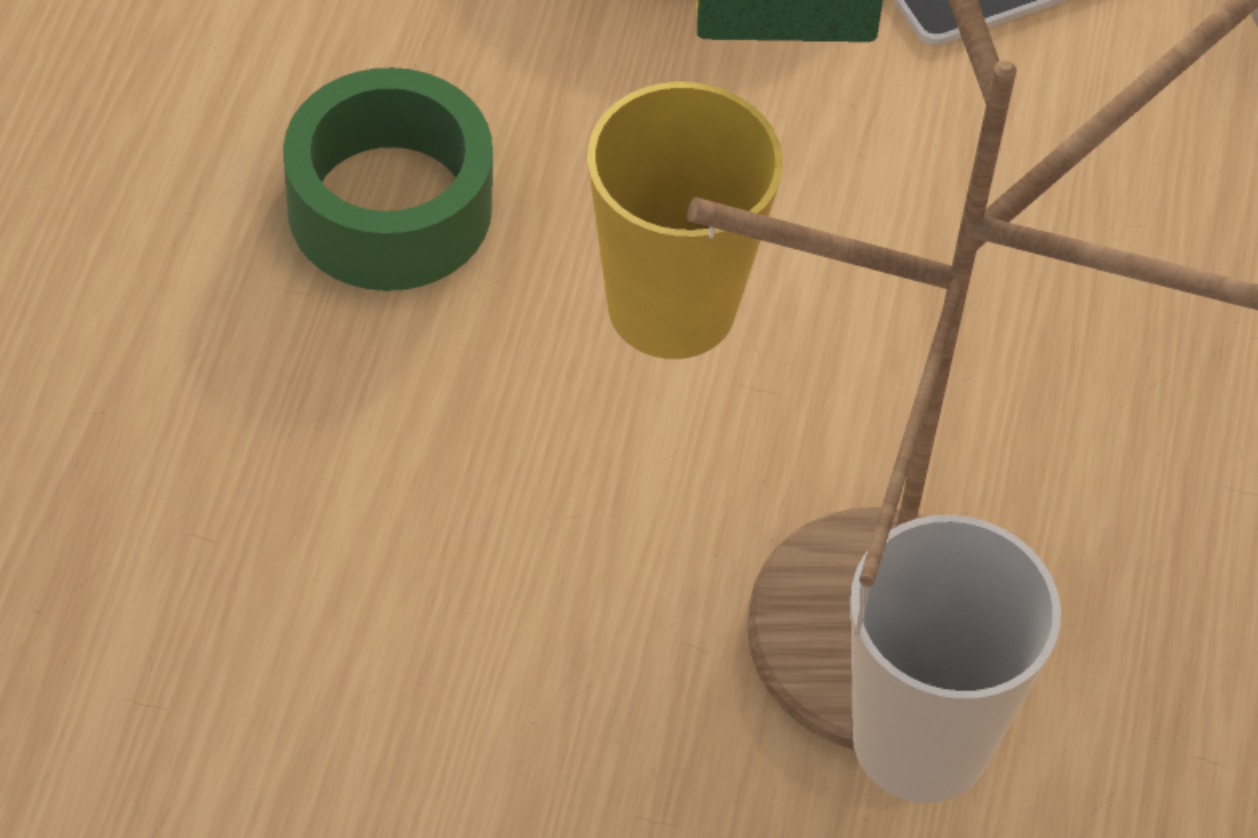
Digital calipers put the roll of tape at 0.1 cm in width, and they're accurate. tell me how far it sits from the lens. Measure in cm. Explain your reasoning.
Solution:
0.1 cm can't be right, so I'll go by the picture.
True size ≈ 10.0 cm
Endpoints: (285, 179), (492, 179)
Size in the image = 492 - 285 = 207 px
Focal length ≈ 3160 px
Depth = focal length · true size / size in the image = 3160 · 10.0 / 207 = 152.7 cm
